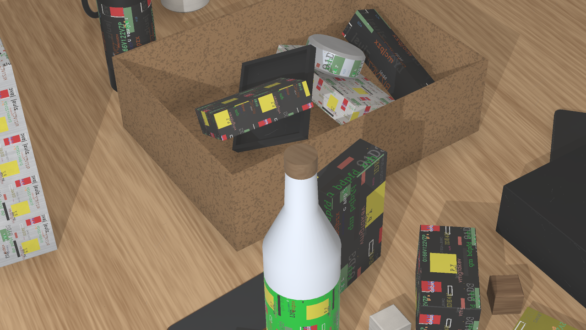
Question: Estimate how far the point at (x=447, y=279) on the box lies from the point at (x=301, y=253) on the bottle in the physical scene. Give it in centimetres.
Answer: 21.7 cm.

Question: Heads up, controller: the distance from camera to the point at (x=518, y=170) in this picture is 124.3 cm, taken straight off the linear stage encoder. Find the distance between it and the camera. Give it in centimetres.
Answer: 124.3 cm.

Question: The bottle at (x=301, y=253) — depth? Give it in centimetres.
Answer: 86.4 cm.

